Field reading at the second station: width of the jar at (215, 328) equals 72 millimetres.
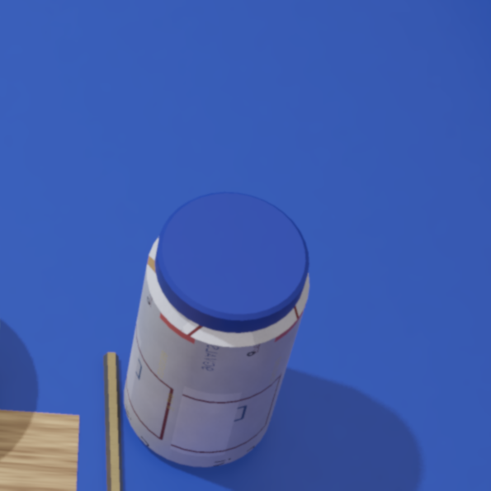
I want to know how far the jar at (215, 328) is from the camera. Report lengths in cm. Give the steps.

Physical size ≈ 7.2 cm (as stated)
Endpoints: (138, 314), (292, 345)
Apparent size = √((292 - 138)² + (345 - 314)²) = 157 px
Focal length ≈ 2070 px
Depth = focal length · physical size / apparent size = 2070 · 7.2 / 157 = 94.9 cm
